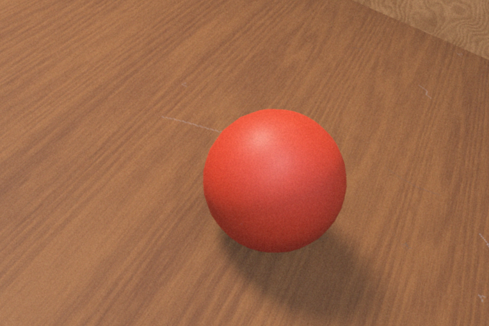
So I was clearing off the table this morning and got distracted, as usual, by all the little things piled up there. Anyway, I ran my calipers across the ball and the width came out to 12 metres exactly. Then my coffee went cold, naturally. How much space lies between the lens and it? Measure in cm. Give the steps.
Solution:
12 metres can't be right, so I'll go by the picture.
Physical size ≈ 4.1 cm
Edges: (223, 130), (325, 231)
Size in pixels = √((325 - 223)² + (231 - 130)²) = 144 px
Focal length ≈ 660 px
Depth = focal length × physical size / size in pixels = 660 × 4.1 / 144 = 18.8 cm
